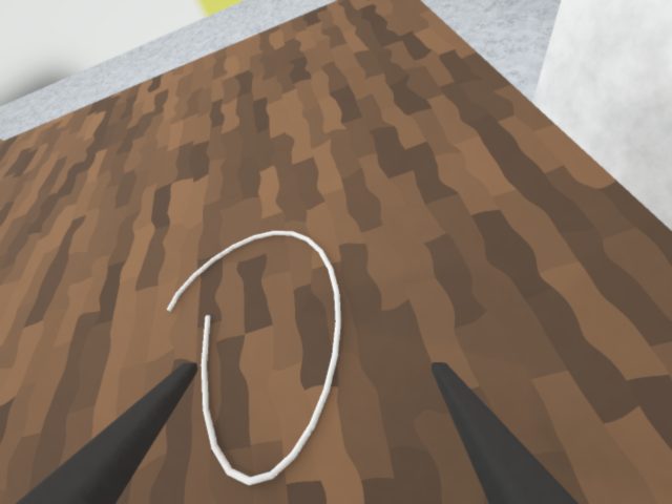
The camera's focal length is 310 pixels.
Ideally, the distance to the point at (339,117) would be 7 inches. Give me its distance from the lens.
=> About 11.3 inches
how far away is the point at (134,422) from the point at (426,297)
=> About 5.6 inches
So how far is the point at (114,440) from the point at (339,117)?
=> About 10.9 inches
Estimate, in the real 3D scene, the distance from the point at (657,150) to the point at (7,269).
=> About 31.6 inches
